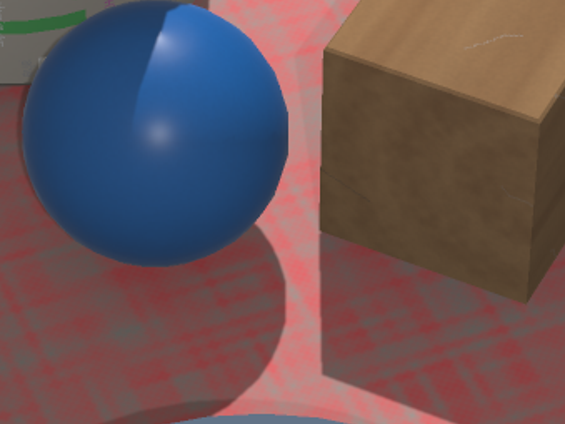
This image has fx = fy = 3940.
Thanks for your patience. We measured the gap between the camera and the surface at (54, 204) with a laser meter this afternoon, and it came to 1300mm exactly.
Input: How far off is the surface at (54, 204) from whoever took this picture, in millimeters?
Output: 1300mm.
